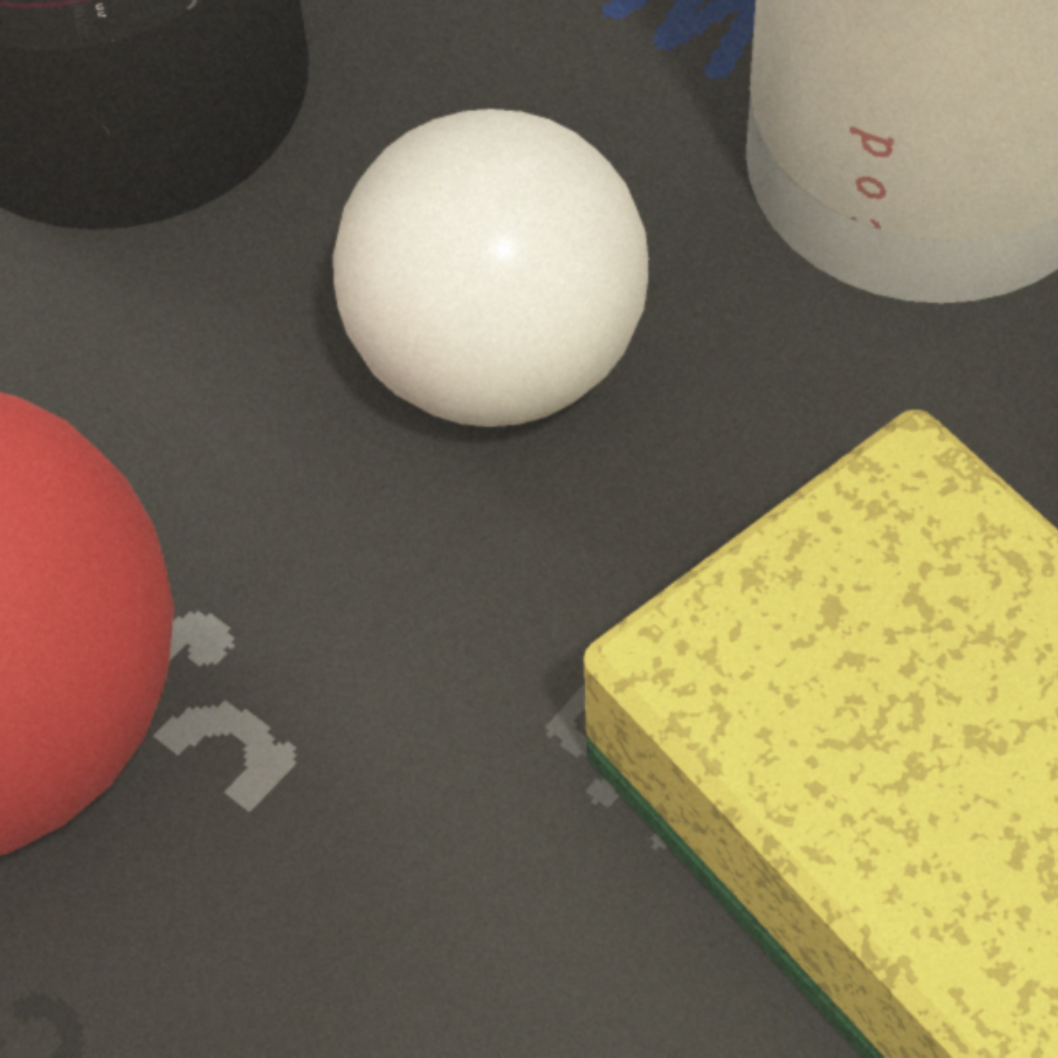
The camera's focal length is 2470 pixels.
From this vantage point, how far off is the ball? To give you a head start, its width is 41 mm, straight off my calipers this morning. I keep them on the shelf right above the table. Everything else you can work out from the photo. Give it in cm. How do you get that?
Real span = 4.1 cm, as given
Edge pixels: (334, 267), (647, 267)
Span in pixels = 647 − 334 = 313 px
Depth = focal length × real span ÷ span in pixels = 2470 × 4.1 ÷ 313 = 32.4 cm
